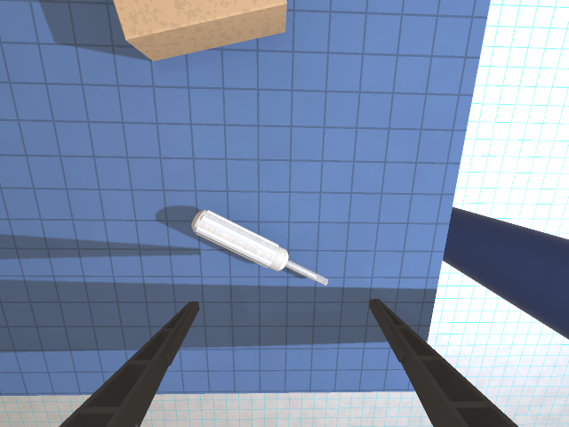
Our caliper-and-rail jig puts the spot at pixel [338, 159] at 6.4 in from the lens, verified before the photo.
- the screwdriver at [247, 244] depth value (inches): 6.2
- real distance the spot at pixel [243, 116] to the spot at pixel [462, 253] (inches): 13.2
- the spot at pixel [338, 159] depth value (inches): 6.4
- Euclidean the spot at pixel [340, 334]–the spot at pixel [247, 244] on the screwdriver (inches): 4.5
